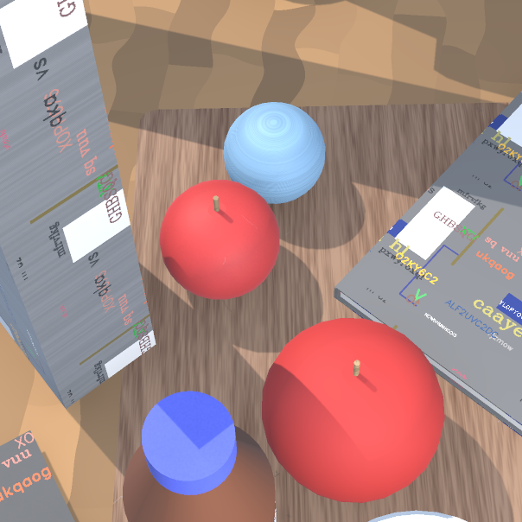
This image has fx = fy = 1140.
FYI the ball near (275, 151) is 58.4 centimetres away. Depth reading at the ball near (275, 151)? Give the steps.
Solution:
Distance ~ 58.4 cm (your figure)
Answer: 58.4 cm
